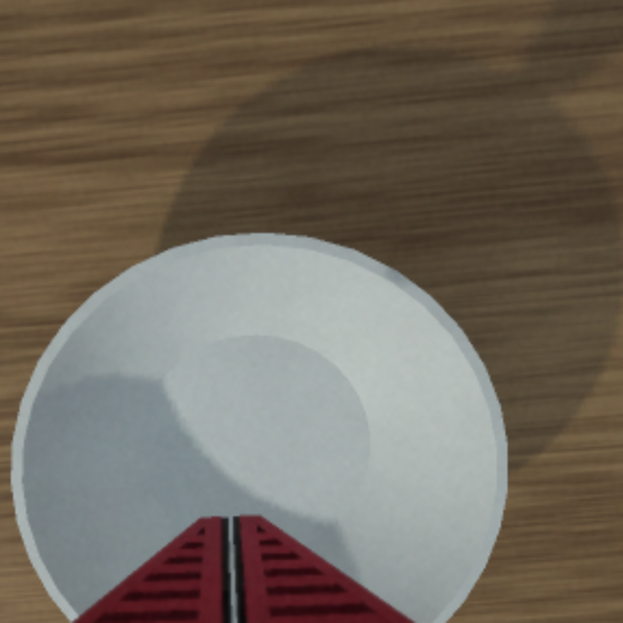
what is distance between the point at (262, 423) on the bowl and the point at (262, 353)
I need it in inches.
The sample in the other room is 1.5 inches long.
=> About 0.9 inches.
